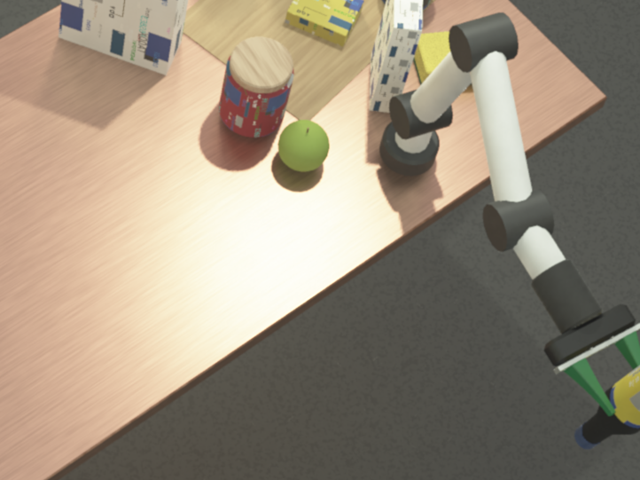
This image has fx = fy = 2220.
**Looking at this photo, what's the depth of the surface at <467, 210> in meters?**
~3.69 m

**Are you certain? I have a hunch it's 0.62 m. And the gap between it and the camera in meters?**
~3.69 m

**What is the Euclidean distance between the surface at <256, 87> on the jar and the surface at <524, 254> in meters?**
~0.46 m

